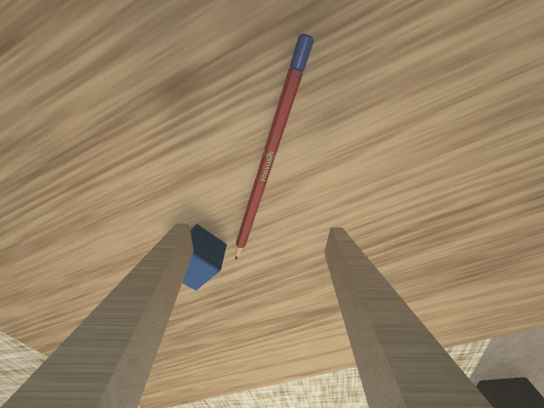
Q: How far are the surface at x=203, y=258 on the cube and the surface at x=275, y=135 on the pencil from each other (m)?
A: 0.087 m
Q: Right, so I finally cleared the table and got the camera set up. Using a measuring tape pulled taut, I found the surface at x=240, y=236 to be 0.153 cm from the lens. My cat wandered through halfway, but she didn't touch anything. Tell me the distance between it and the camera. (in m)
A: It looks closer to 0.153 m, so I'd double-check that 0.153 cm.
